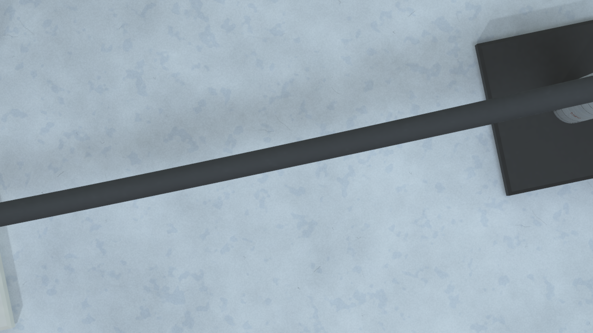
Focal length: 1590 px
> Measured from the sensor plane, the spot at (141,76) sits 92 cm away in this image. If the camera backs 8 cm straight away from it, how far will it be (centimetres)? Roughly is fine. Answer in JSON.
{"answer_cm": 100}
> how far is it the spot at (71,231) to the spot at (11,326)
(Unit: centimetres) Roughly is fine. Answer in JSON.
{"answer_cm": 6}
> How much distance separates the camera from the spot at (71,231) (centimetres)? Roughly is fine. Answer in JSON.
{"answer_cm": 92}
